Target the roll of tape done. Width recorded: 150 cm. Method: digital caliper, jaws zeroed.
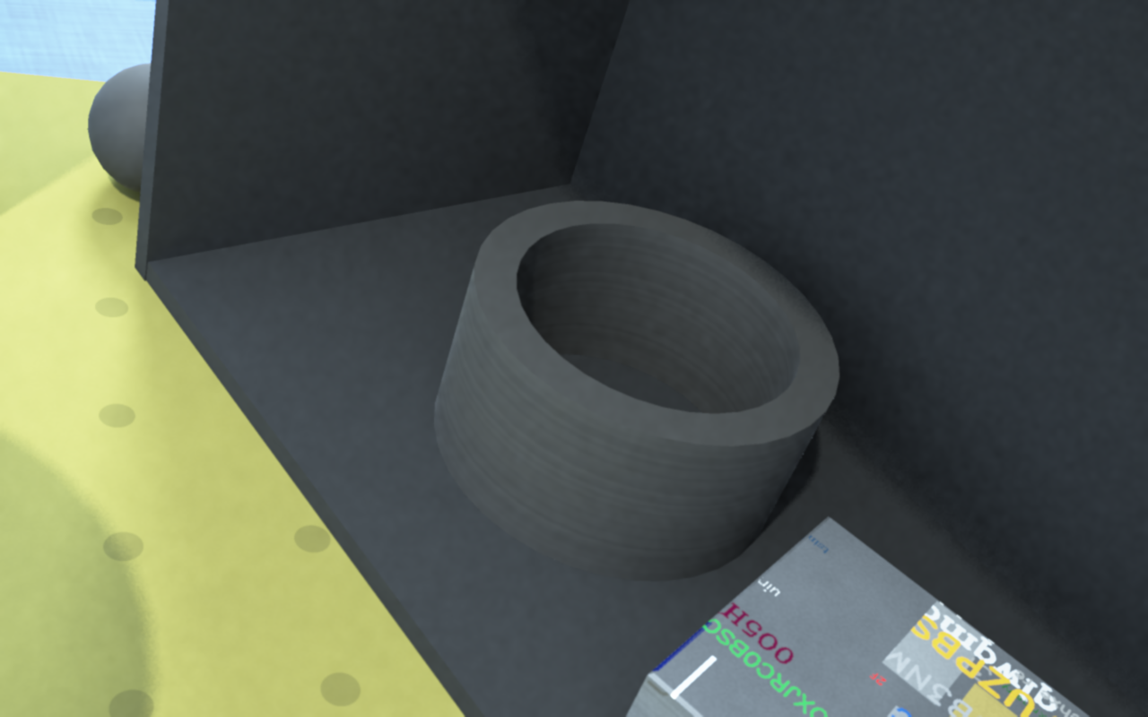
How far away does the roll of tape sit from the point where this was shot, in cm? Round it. around 29 cm
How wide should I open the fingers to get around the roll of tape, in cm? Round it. I think there's been a mix-up: it looks like 9 cm, not 150 cm.
